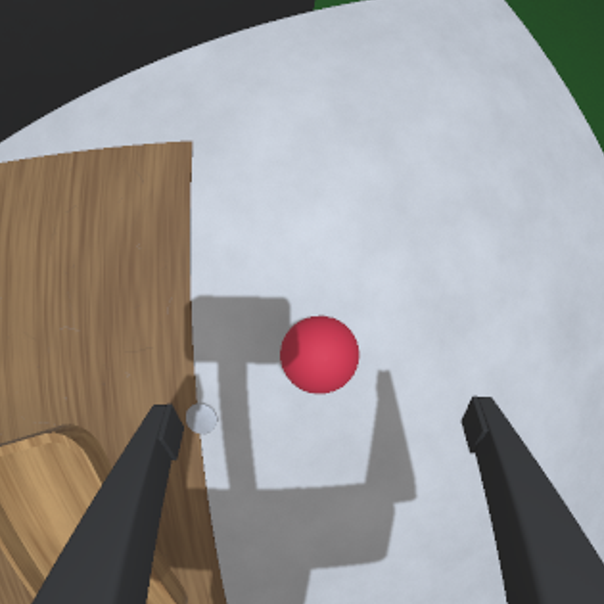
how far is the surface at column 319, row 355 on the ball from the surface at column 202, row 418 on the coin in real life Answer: 0.086m
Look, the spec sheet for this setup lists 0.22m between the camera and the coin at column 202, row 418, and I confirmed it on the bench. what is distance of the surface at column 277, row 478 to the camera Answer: 0.226m
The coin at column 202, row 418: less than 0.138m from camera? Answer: no
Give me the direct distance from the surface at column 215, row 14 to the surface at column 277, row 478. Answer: 0.734m
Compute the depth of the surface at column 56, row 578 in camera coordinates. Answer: 0.072m
